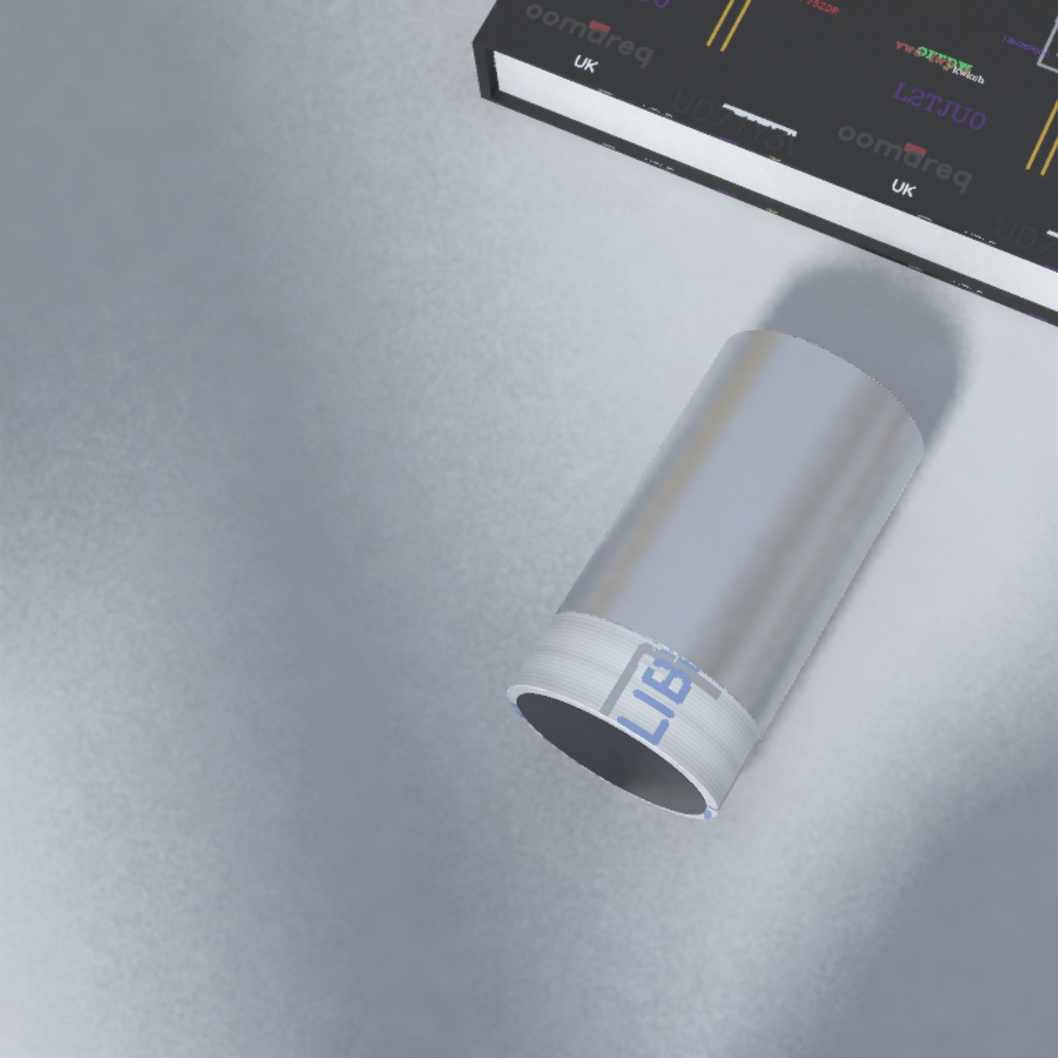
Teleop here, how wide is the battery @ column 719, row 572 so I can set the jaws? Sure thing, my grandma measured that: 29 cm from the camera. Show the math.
Distance = 29.0 cm (your figure)
Endpoints: (622, 506), (821, 630)
Apparent size = sqrt((821 - 622)^2 + (630 - 506)^2) = 234 px
Focal length: about 2140 px
True size = distance * apparent size / focal length = 29.0 * 234 / 2140 = 3.2 cm
